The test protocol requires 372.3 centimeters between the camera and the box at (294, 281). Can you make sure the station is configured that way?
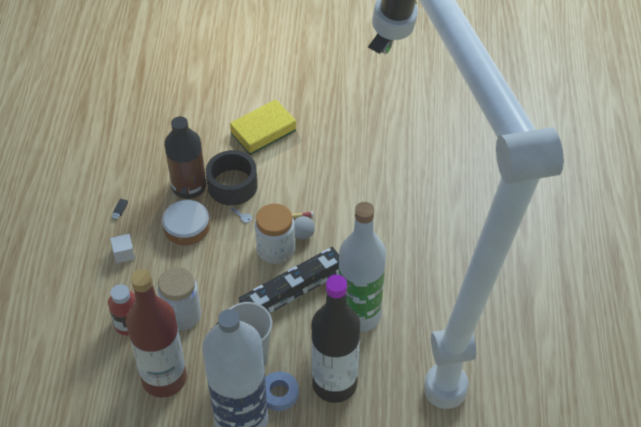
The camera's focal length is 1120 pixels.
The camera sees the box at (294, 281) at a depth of 195.1 centimeters.
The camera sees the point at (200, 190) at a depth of 211 centimeters.
